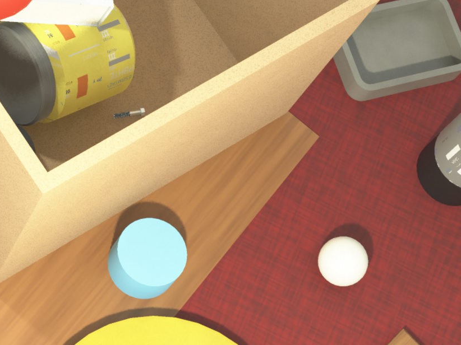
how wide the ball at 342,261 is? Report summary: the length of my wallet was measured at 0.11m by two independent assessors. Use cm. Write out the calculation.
Distance ≈ 146.1 cm
Edge pixels: (325, 243), (360, 278)
Apparent size = sqrt((360 - 325)^2 + (278 - 243)^2) = 49 px
Focal length ≈ 1840 px
Real size = distance * apparent size / focal length = 146.1 * 49 / 1840 = 3.9 cm
